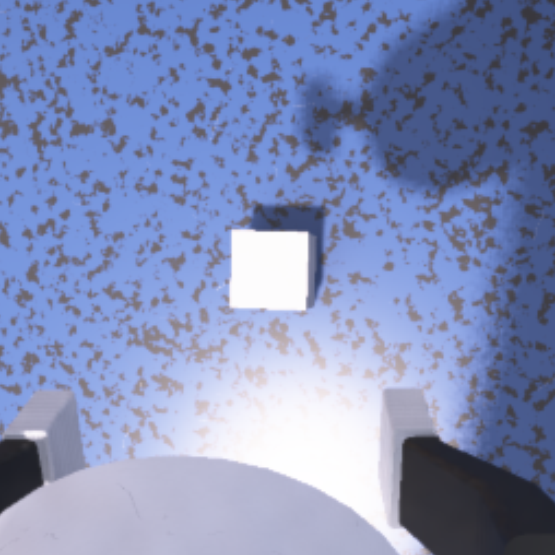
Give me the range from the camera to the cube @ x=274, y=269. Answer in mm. The cube @ x=274, y=269 sits about 358 mm away.
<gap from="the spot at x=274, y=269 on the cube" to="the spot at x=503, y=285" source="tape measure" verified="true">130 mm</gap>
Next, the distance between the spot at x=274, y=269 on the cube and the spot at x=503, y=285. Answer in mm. 130 mm
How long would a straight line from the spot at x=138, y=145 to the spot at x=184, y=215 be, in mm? I get 49 mm.
